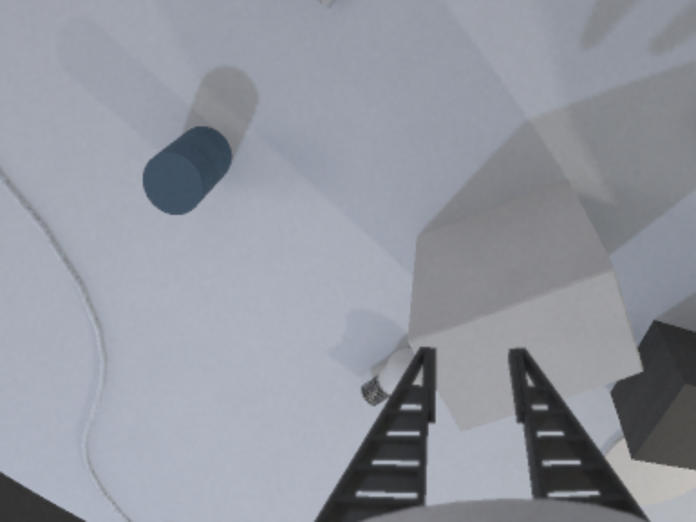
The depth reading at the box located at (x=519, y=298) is 7.5 in.
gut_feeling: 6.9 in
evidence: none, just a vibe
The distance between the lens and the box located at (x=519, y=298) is 7.5 in.
